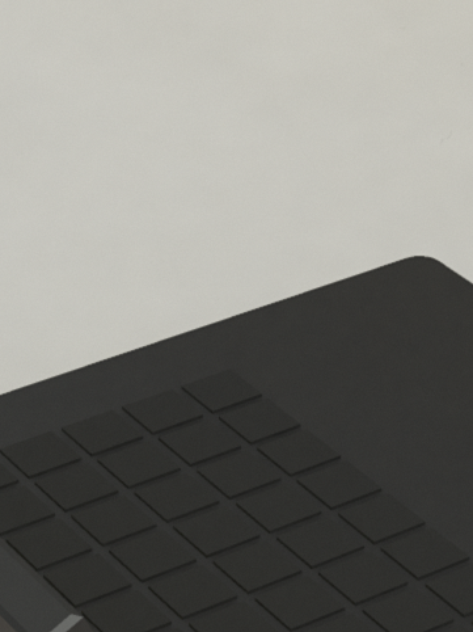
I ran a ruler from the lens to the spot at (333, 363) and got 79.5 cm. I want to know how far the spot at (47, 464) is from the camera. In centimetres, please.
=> About 75.1 cm.
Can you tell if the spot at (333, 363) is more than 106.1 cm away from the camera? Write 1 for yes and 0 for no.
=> 0
